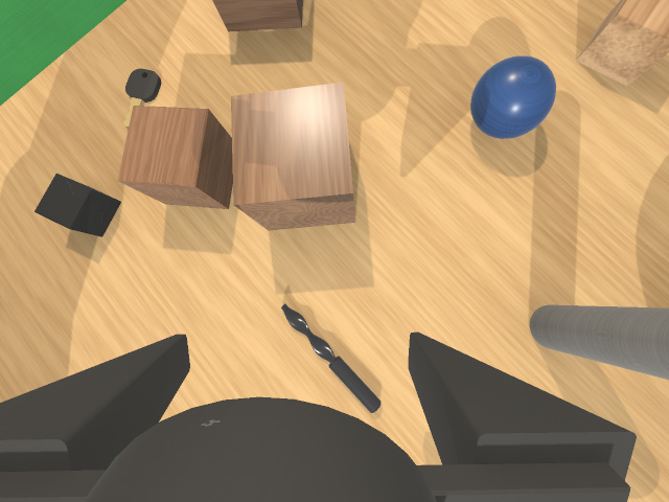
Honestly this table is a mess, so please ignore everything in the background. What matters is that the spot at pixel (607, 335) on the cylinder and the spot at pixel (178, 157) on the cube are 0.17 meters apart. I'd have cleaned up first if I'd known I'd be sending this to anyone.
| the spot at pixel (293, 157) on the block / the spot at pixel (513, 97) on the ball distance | 0.095 meters |
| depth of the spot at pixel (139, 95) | 0.18 meters |
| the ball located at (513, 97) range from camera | 0.132 meters |
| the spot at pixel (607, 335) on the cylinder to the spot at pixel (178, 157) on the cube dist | 0.17 meters |
